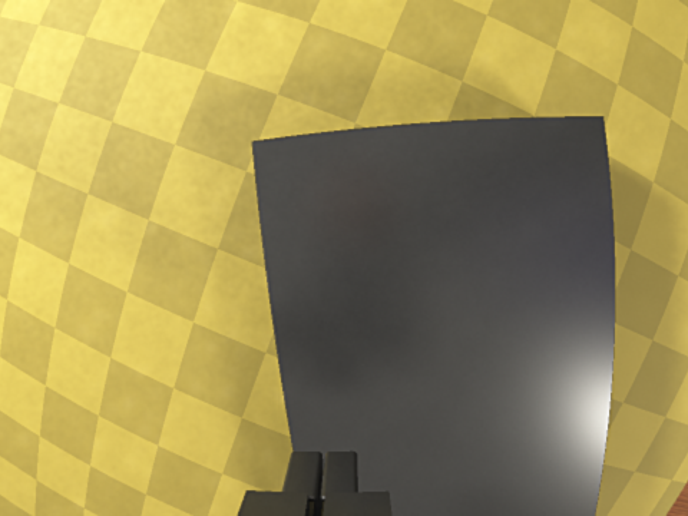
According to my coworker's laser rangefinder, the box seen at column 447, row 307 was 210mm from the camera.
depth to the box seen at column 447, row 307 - 210mm
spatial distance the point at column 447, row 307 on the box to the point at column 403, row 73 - 144mm
